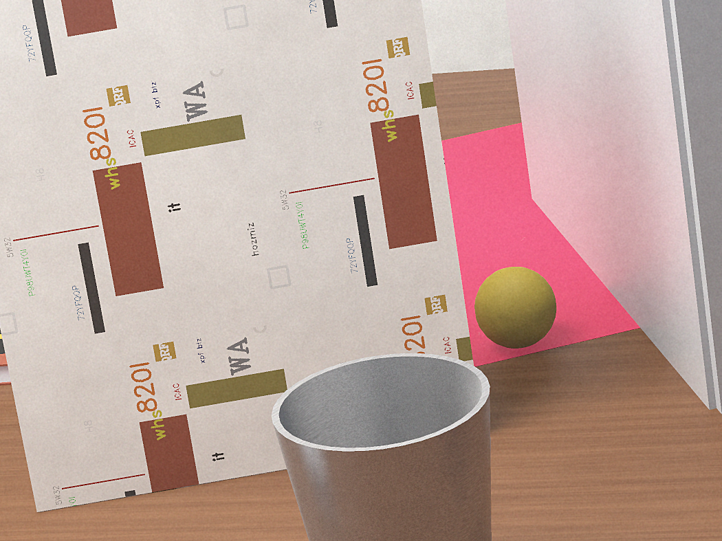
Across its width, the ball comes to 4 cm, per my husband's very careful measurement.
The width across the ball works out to 4 cm.
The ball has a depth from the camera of 174 cm.
